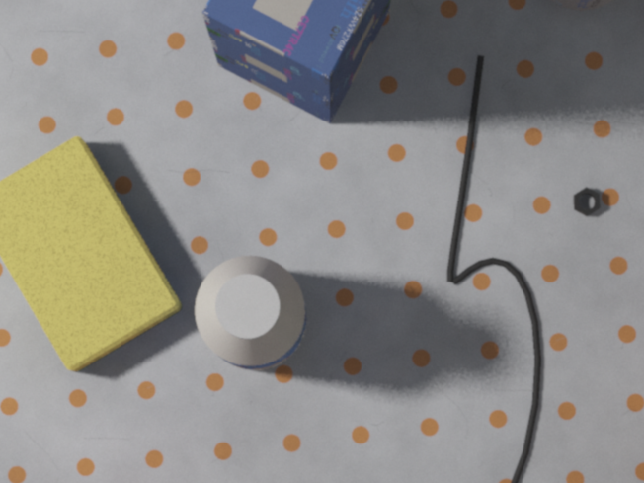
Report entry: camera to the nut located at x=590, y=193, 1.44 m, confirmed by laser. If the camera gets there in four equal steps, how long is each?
0.36 m

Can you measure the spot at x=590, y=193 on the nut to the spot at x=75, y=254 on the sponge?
About 0.23 m

